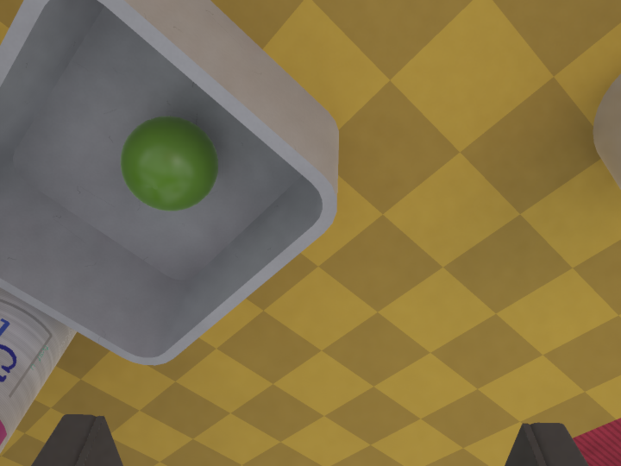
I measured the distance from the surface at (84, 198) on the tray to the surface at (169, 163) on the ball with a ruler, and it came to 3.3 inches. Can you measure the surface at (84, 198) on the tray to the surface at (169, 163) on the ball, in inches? 3.3 inches.
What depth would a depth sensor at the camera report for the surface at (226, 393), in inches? Roughly 13.2 inches.
